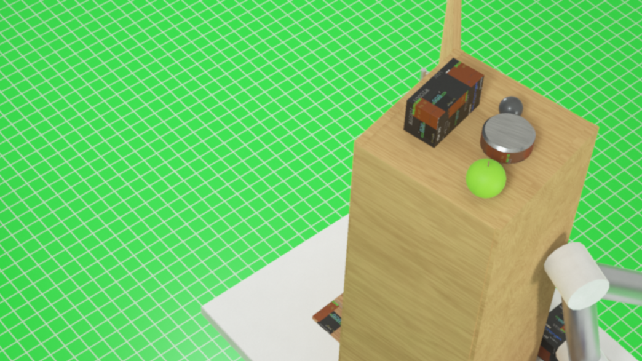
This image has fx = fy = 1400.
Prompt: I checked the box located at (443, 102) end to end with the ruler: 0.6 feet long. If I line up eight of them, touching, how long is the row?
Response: 4.8 feet

